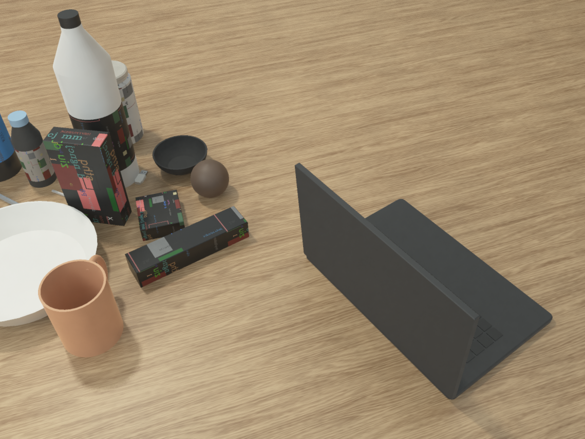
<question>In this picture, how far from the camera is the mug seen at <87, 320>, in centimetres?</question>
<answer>74.6</answer>
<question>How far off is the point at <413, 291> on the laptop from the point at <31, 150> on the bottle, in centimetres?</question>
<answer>69.3</answer>
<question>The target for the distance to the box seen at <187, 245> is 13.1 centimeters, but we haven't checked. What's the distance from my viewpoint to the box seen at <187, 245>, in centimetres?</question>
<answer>89.4</answer>
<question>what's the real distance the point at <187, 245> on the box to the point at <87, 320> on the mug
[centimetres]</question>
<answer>20.1</answer>
